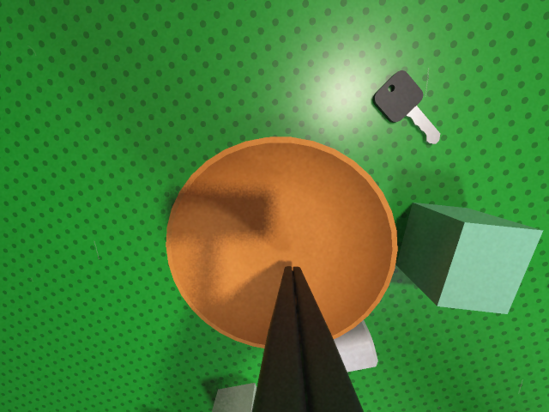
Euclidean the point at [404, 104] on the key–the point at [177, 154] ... 15.2 cm
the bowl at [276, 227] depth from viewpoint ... 15.4 cm
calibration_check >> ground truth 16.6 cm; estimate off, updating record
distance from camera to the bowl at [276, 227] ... 16.6 cm
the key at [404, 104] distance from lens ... 14.2 cm
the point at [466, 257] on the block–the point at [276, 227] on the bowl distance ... 11.6 cm
